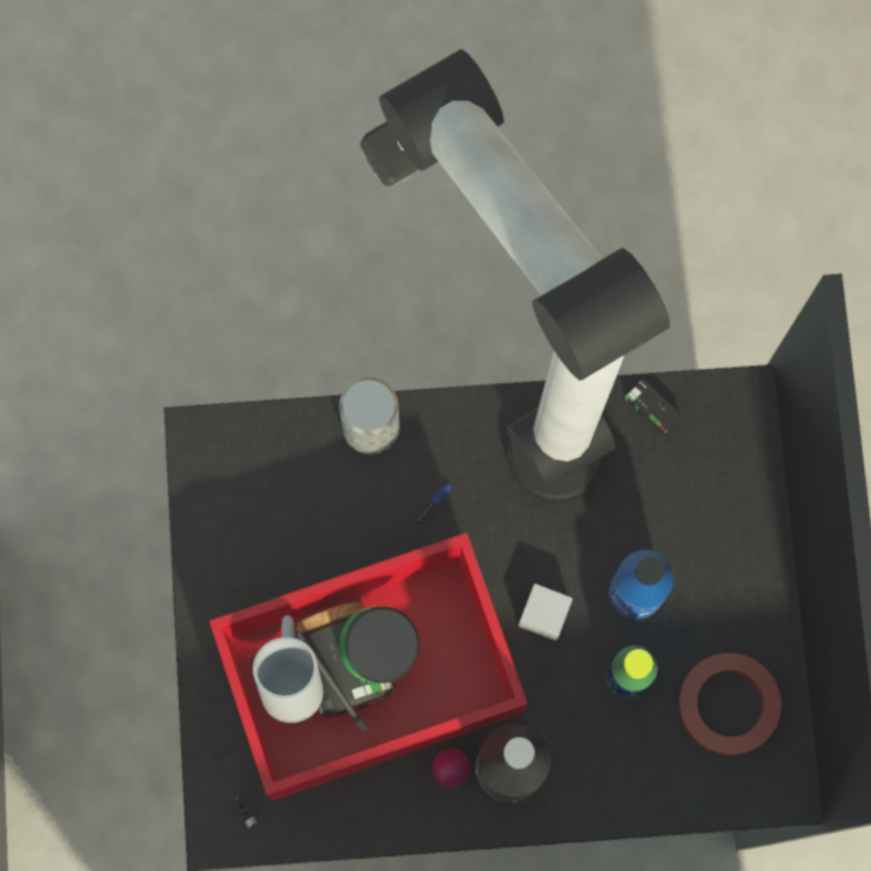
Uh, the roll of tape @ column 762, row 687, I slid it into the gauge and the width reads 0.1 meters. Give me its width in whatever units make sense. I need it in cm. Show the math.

Actual size ~ 10.0 cm (from the question)
No estimate is needed, so the answer is 10.0 cm.
